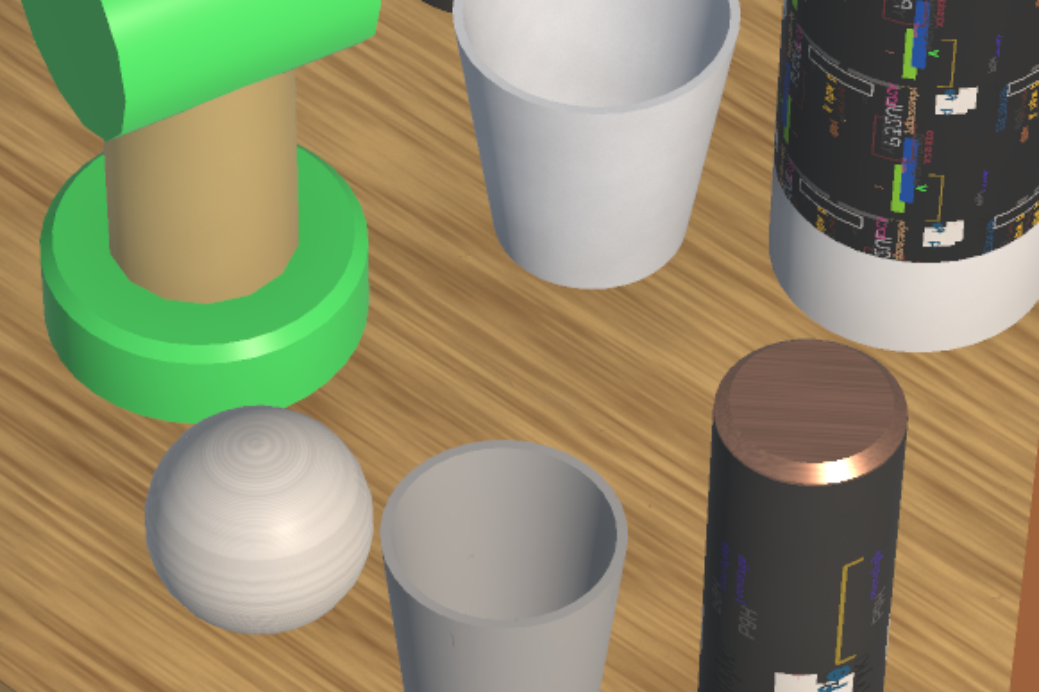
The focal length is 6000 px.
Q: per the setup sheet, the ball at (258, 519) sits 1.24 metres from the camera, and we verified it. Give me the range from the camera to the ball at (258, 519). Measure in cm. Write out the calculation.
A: Depth = 124.0 cm (your figure)
So the depth is 124.0 cm.
